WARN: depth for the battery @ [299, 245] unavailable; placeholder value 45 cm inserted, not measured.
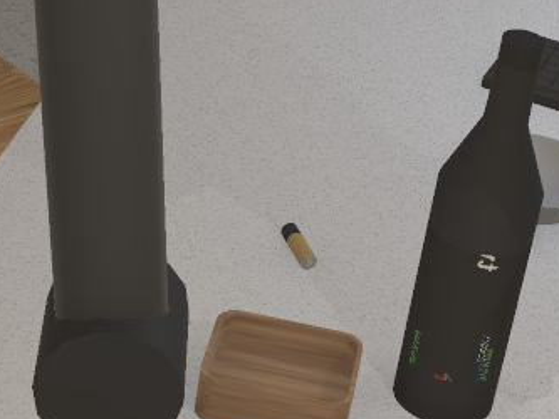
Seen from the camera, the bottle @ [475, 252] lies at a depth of 141 cm.
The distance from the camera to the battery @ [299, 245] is 165 cm.
